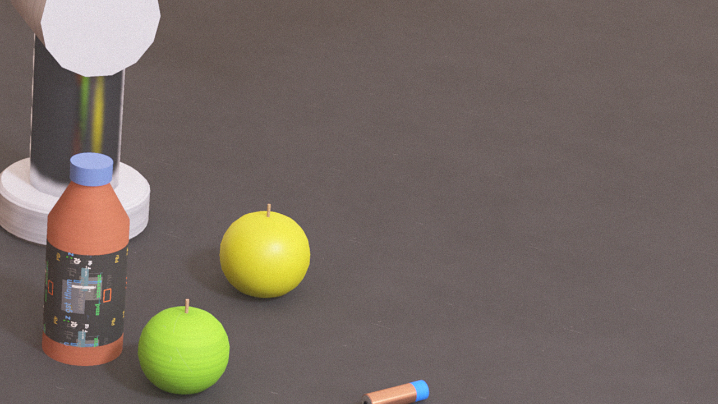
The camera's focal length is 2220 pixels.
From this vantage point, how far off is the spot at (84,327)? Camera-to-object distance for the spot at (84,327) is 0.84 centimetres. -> Roughly 159 centimetres. The 0.84 centimetres figure must have the wrong number or unit.
